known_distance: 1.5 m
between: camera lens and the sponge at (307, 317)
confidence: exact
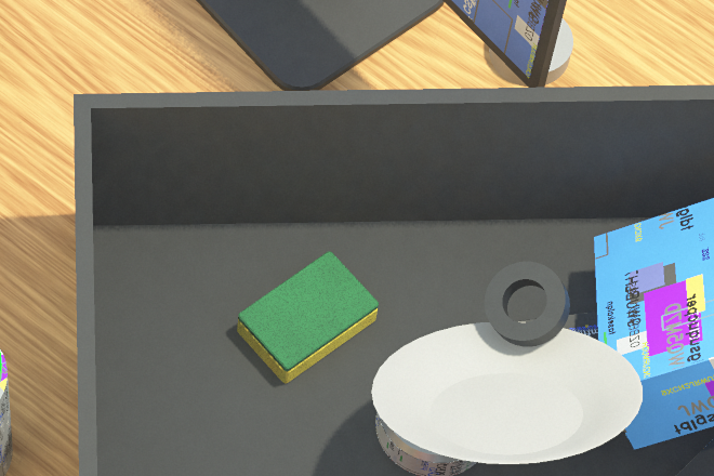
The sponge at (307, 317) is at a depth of 1.5 m.
